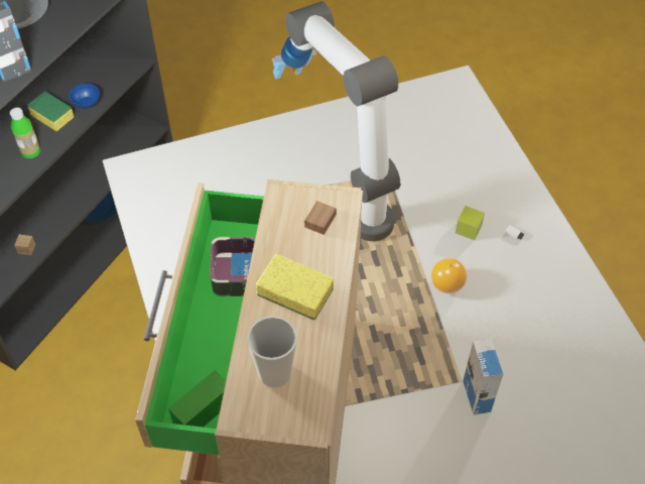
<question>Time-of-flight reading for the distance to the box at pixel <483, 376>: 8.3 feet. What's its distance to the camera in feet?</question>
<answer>The camera is separated from the box at pixel <483, 376> by 8.3 feet.</answer>
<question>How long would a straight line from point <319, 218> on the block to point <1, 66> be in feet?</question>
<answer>The segment joining point <319, 218> on the block and point <1, 66> has a length of 4.7 feet.</answer>
